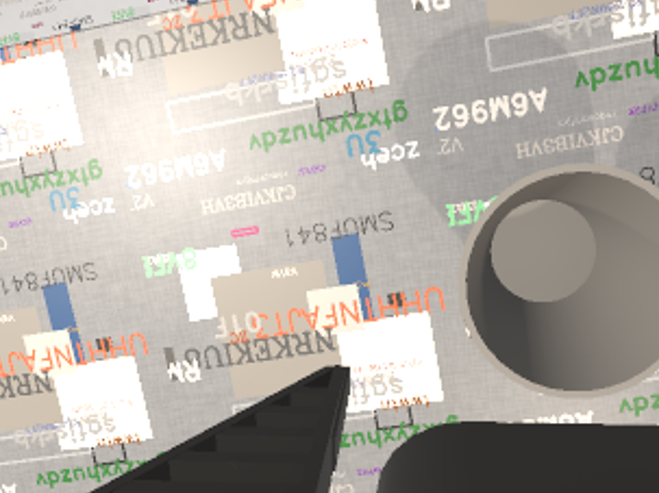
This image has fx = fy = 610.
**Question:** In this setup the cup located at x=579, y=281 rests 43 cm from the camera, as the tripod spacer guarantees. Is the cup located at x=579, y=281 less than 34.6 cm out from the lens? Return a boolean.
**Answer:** false

